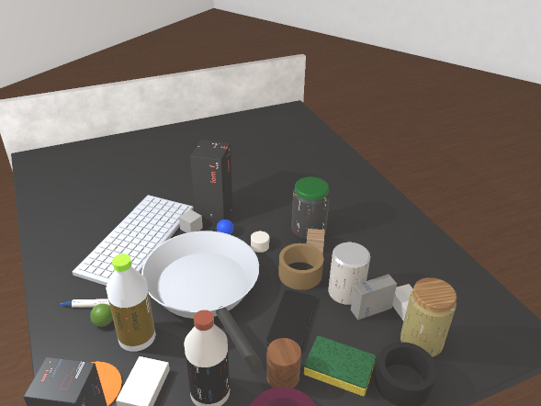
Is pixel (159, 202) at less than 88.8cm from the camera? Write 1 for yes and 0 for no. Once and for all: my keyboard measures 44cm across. 0
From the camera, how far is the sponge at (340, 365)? 93cm
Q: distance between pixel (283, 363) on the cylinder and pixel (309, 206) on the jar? 39.9cm
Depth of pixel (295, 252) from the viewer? 116.1cm
